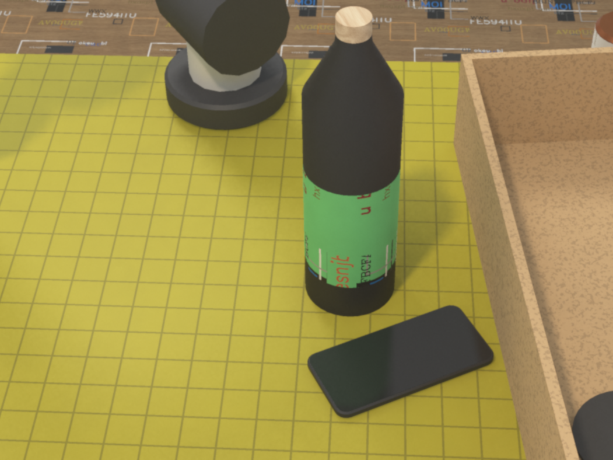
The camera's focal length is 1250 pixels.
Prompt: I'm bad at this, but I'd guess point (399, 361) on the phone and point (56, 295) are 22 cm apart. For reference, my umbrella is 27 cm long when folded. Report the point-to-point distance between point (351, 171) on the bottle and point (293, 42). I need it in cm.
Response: Estimated: 198 cm.

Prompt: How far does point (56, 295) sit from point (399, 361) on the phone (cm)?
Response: It's about 34.4 cm.

